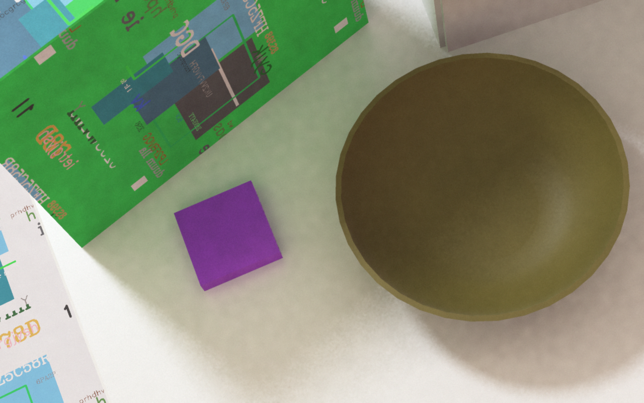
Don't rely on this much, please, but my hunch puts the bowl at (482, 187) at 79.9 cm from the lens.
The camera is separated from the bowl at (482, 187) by 67.3 cm.
